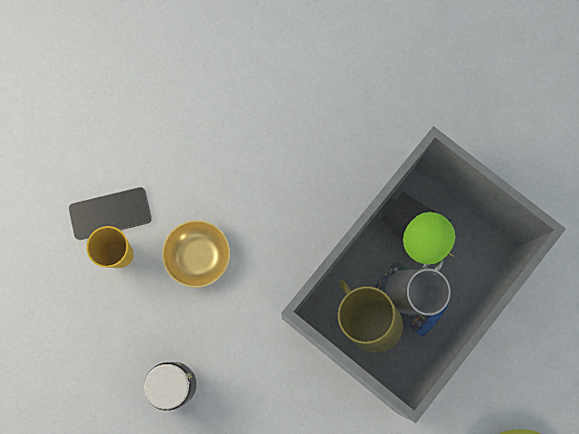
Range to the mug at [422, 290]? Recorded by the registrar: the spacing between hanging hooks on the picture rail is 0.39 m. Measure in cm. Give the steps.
Actual span ≈ 9.5 cm
Endpoints: (391, 299), (448, 284)
Apparent span = √((448 − 391)² + (299 − 284)²) = 59 px
Focal length ≈ 850 px
Distance = focal length × actual span ÷ apparent span = 850 × 9.5 ÷ 59 = 136.9 cm
